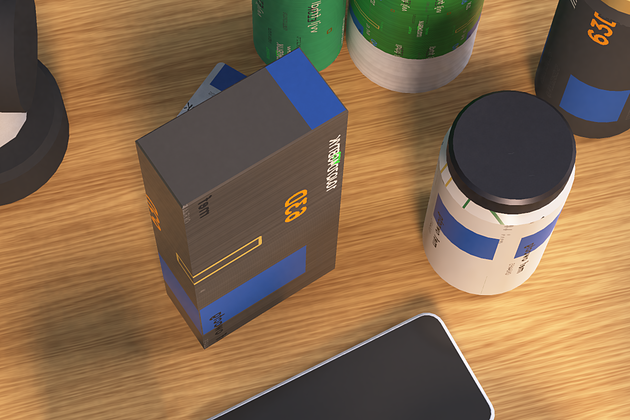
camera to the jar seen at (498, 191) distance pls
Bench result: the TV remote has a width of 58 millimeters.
approx. 702 millimeters

